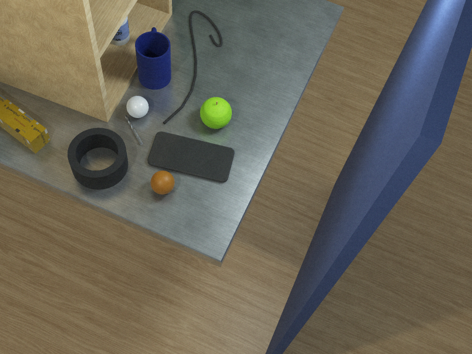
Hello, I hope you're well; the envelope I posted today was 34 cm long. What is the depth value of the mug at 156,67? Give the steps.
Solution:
Physical size ≈ 12.1 cm
Opposite edges: (152, 27), (154, 89)
Size in the image = √((154 − 152)² + (89 − 27)²) = 62 px
Focal length ≈ 590 px
Depth = focal length × physical size / size in the image = 590 × 12.1 / 62 = 115.1 cm
